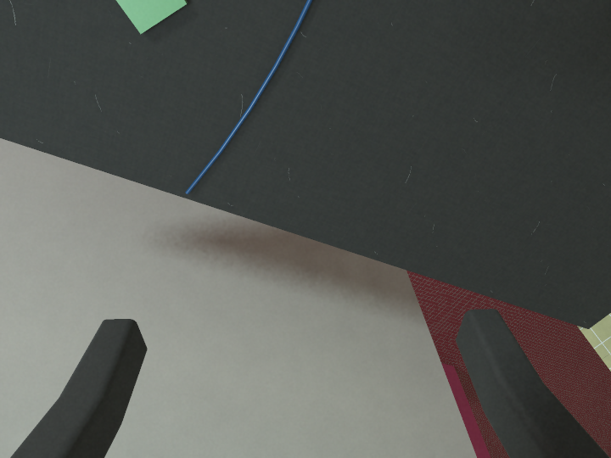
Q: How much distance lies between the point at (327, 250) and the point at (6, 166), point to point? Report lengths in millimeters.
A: 736
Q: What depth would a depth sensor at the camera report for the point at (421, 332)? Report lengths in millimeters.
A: 992
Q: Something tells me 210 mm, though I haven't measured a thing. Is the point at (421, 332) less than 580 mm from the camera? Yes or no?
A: No
